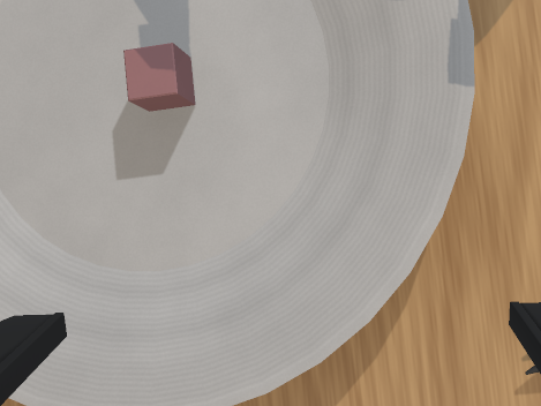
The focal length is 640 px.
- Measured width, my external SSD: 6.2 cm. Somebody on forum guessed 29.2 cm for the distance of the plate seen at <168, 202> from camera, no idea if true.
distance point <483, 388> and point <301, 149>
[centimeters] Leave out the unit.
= 10.7
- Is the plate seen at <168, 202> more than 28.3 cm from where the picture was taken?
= No.
